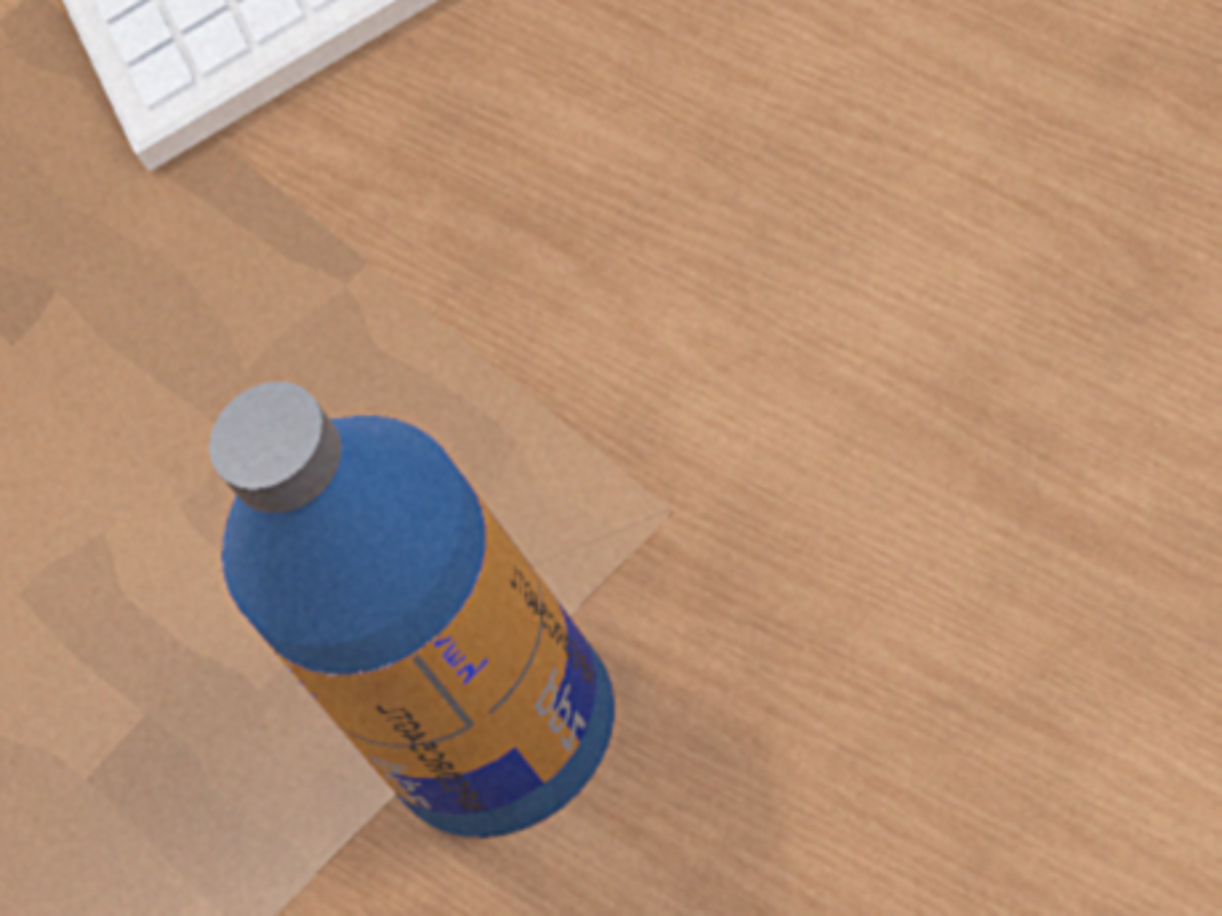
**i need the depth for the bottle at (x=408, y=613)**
approximately 1.34 meters

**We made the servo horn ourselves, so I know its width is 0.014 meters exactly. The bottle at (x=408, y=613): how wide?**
approximately 0.06 meters

